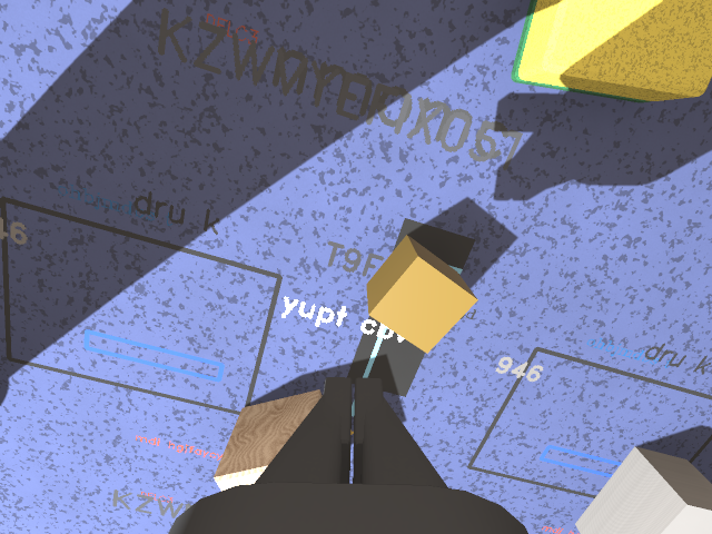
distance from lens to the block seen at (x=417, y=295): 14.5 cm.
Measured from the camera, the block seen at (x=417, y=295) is 14.5 cm away.
